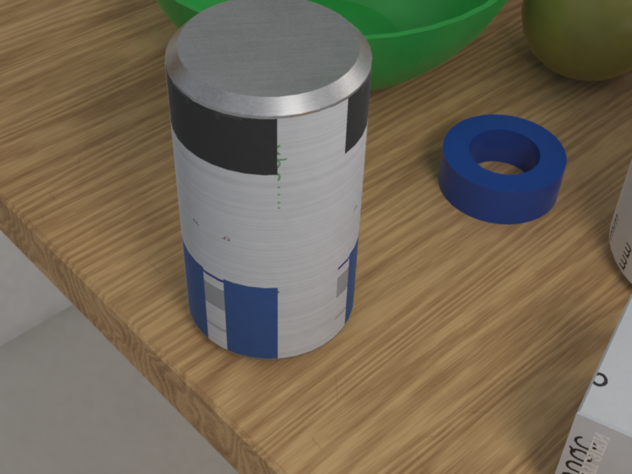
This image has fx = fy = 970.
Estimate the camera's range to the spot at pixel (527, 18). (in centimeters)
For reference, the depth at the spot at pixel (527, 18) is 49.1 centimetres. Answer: 49.1 cm
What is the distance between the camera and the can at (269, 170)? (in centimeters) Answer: 30.2 cm
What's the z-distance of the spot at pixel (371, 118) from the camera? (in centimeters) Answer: 48.2 cm
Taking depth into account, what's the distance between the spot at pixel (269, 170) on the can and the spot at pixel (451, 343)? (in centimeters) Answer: 12 cm
